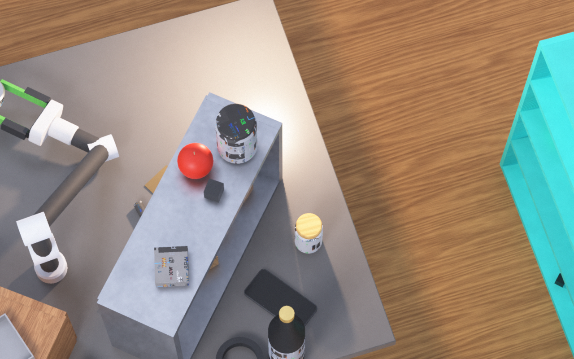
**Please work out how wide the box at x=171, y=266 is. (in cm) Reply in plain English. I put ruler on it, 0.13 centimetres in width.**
0.13 centimetres can't be right. It looks like about 7 centimetres.

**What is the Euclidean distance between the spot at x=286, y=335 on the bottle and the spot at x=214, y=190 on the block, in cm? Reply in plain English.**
Close to 33 centimetres.

